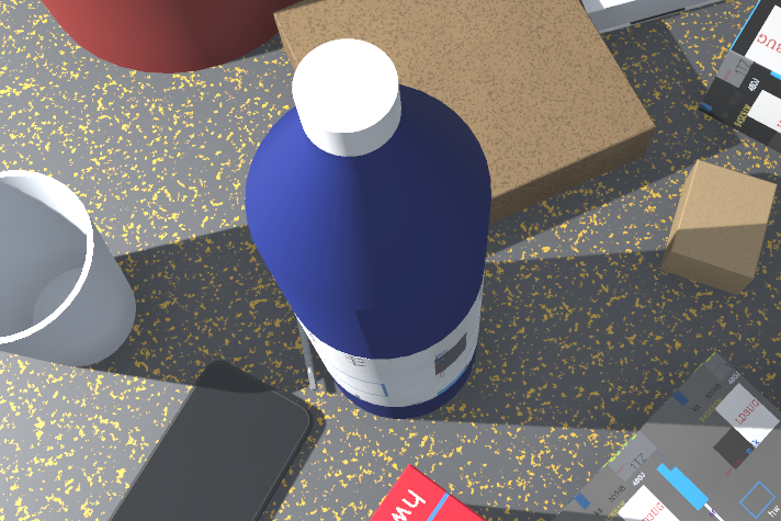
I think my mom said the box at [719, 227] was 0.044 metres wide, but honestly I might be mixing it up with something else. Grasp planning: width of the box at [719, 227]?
Approx. 0.049 metres
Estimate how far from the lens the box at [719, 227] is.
Approx. 0.547 metres
